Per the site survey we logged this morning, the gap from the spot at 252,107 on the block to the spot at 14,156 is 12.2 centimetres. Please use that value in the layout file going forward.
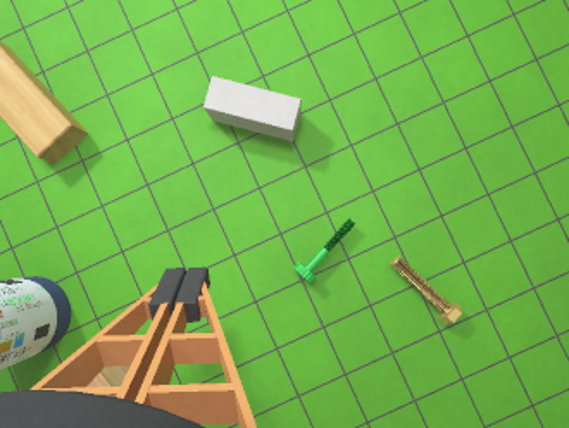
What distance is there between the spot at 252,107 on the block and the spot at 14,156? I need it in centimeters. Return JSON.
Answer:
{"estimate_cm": 12.2}
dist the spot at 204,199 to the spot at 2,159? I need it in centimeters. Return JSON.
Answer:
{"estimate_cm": 10.2}
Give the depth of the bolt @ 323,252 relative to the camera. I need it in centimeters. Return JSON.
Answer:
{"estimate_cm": 18}
